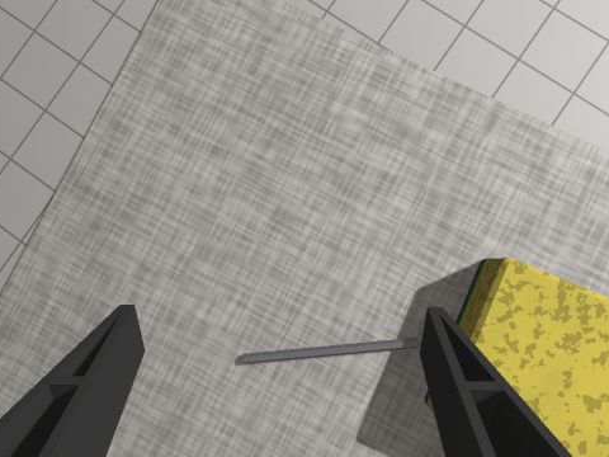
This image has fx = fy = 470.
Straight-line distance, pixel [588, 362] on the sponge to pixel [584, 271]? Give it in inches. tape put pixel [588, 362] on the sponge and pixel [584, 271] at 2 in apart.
2 in.
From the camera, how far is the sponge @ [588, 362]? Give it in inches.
7.6 in.
